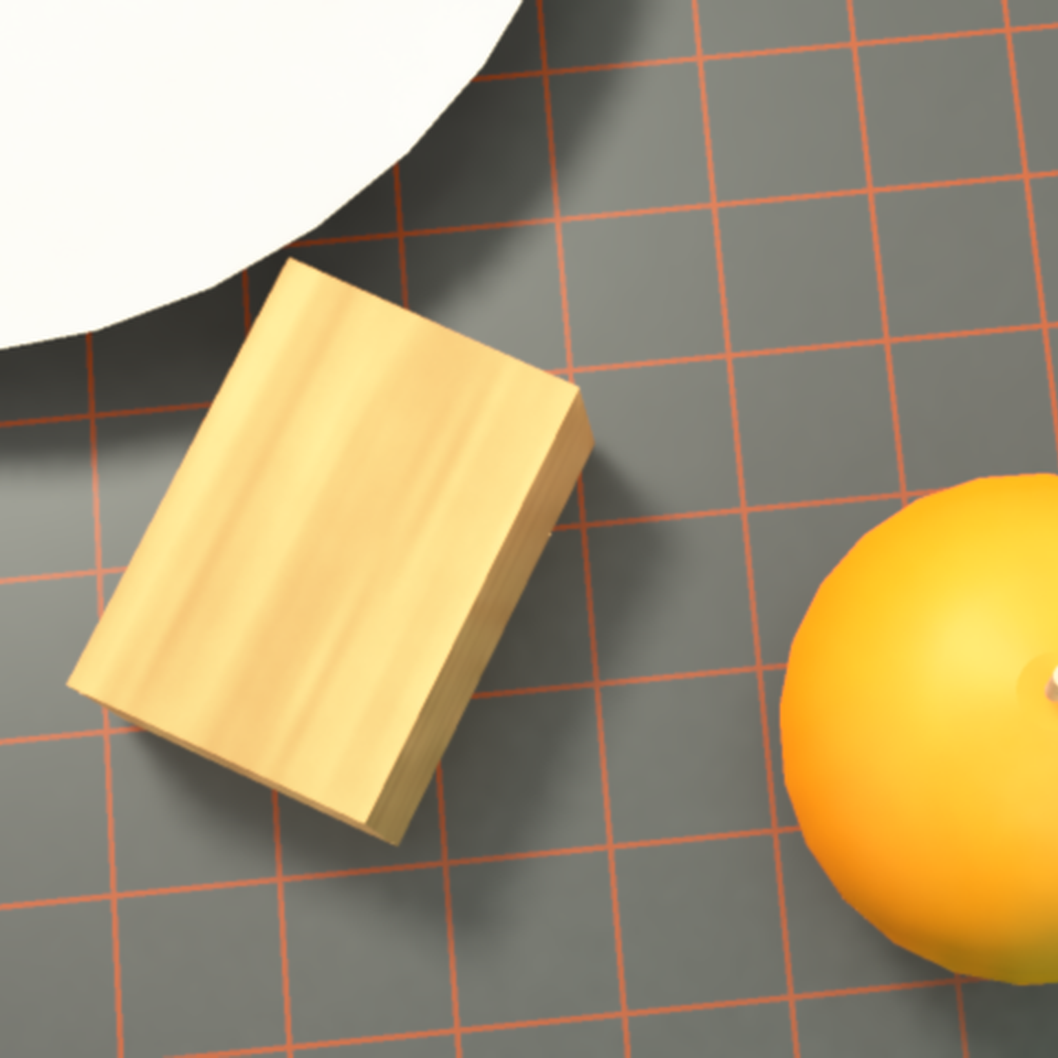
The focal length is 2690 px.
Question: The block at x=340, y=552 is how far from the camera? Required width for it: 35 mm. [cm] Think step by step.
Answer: Physical size ≈ 4.5 cm
Opposite edges: (179, 469), (504, 628)
Size in pixels = sqrt((504 - 179)^2 + (628 - 469)^2) = 362 px
Distance from the camera = focal length * physical size / size in pixels = 2690 * 4.5 / 362 = 33.4 cm
